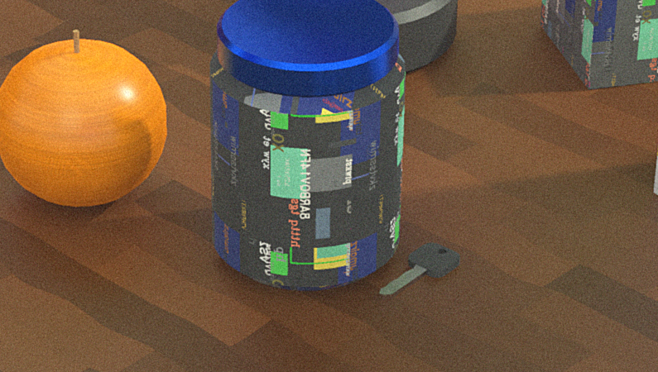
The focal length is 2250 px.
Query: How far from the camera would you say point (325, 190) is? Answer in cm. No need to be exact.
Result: 91 centimetres
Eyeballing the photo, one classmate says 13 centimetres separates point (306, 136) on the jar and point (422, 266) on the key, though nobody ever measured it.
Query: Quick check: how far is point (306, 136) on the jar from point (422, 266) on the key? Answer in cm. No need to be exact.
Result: 9 centimetres
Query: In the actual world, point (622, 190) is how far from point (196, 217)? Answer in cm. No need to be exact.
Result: 19 centimetres
